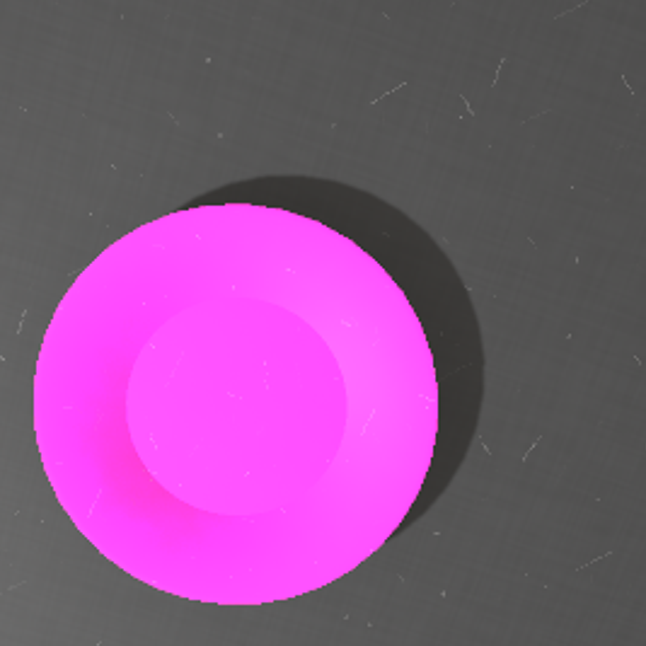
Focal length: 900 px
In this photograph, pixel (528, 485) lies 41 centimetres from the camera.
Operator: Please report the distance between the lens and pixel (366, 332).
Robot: ~39 centimetres
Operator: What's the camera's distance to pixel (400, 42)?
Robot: ~39.4 centimetres
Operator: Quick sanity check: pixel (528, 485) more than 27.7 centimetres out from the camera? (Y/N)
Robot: Y
